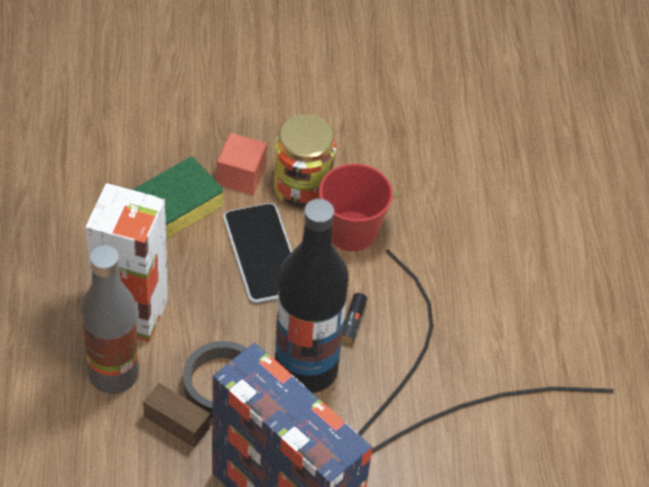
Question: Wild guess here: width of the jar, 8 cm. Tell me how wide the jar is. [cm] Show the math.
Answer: Distance from the camera ≈ 215.1 cm
Opposite edges: (275, 159), (333, 163)
Span in pixels = √((333 − 275)² + (163 − 159)²) = 58 px
Focal length ≈ 1750 px
Physical span = distance from the camera × span in pixels / focal length = 215.1 × 58 / 1750 = 7.1 cm
